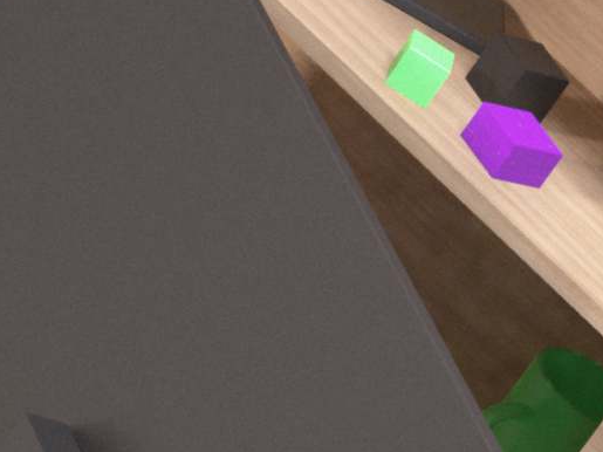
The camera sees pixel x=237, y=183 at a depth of 2.82 meters.
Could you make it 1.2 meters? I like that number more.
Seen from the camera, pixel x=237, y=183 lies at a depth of 2.82 meters.
